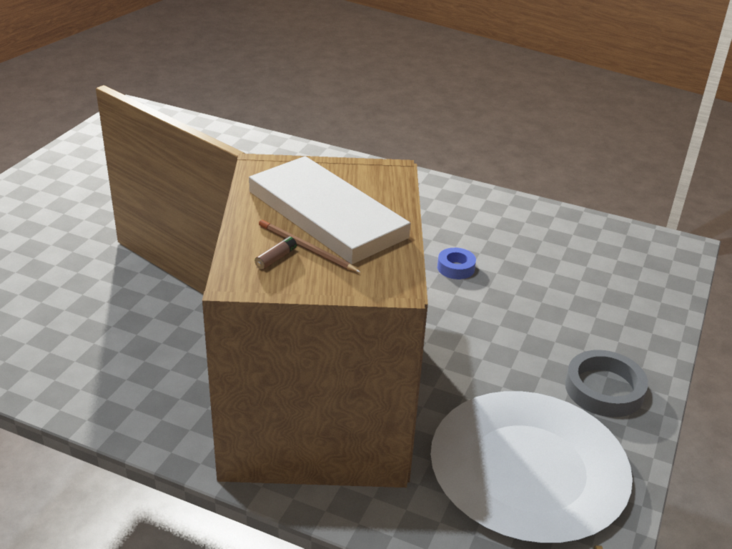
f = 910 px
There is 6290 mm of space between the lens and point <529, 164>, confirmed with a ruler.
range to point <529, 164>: 6290 mm
